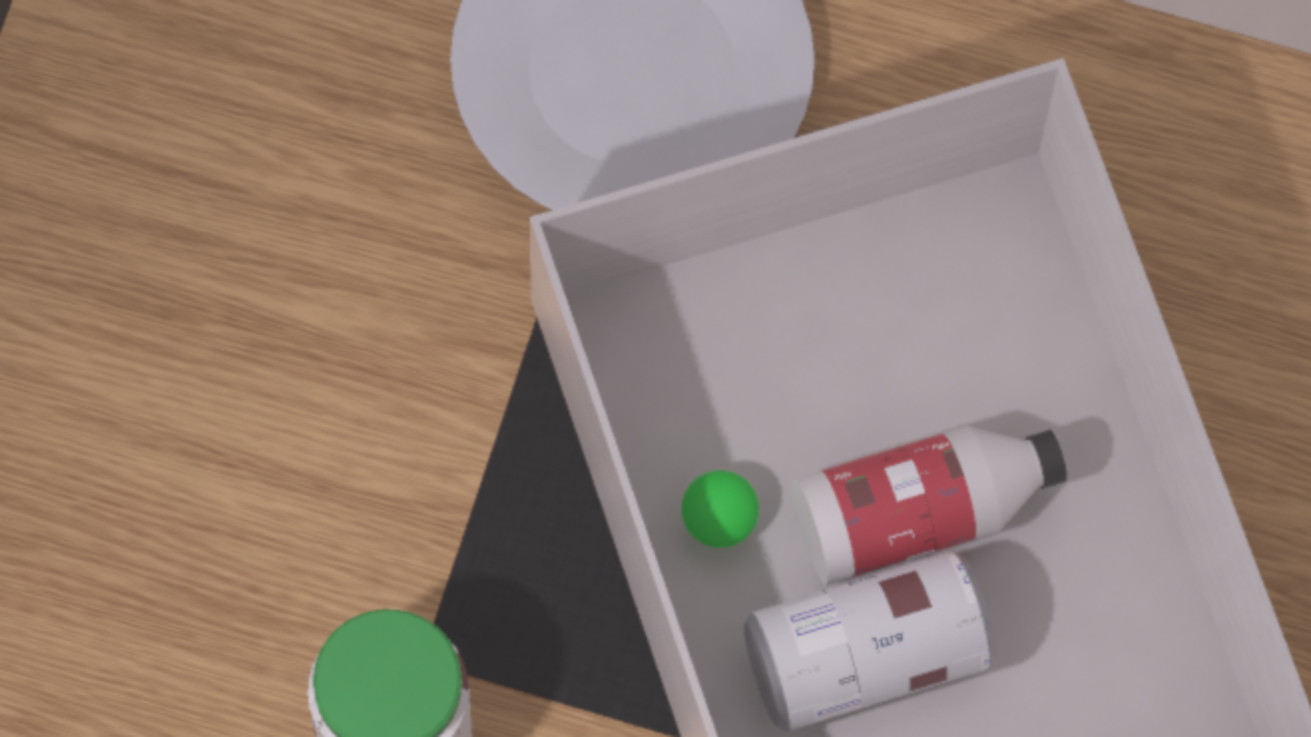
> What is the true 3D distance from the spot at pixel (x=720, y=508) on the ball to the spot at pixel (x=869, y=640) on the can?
0.11 m
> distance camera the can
2.63 m
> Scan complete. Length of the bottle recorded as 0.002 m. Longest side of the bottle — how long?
It looks closer to 0.15 m, so I'd double-check that 0.002 m.
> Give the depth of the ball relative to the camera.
2.67 m
